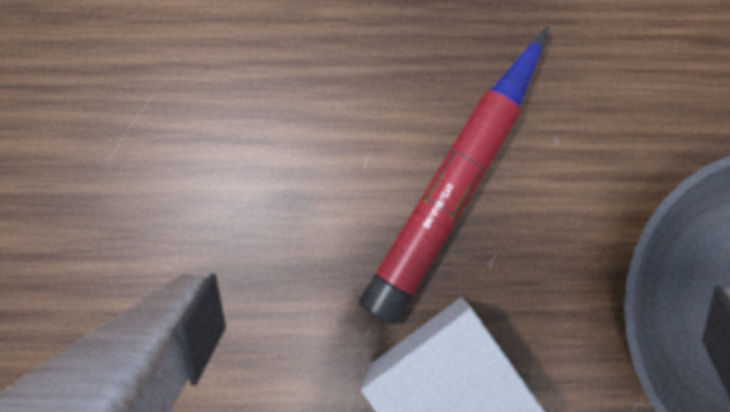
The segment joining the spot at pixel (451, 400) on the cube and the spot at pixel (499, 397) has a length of 15 mm.
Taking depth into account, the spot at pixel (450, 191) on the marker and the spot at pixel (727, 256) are 109 mm apart.
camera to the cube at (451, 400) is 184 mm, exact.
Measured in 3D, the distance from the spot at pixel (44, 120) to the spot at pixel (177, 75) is 50 mm.
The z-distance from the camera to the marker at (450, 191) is 212 mm.
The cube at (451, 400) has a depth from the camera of 184 mm.
